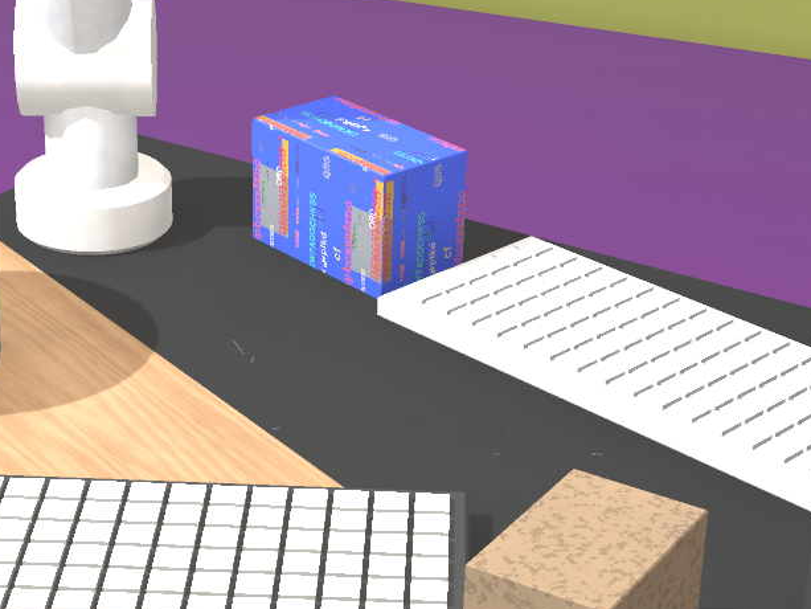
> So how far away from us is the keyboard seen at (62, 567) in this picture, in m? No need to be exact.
Close to 0.95m.
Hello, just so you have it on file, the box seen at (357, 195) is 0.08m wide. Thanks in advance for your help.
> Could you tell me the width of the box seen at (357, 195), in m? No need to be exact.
0.08m wide.
